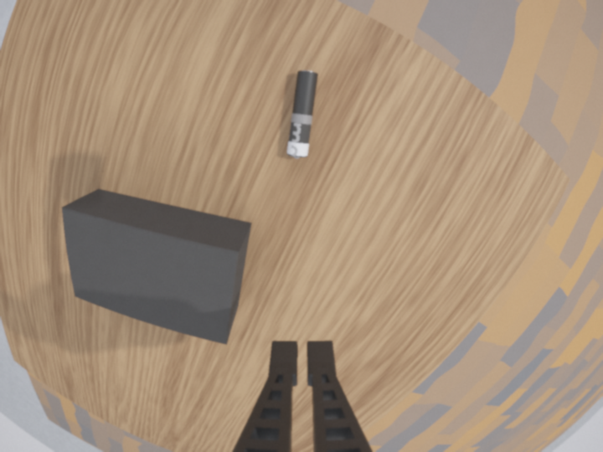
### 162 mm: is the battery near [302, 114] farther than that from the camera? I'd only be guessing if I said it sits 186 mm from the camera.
No.

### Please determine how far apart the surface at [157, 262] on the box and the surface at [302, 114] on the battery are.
Approx. 103 mm.

